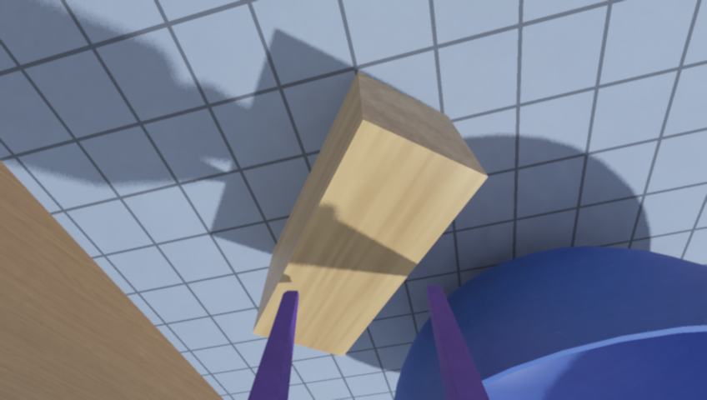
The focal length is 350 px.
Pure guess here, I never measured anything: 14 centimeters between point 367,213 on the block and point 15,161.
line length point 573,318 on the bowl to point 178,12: 17 centimeters
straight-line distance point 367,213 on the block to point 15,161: 16 centimeters
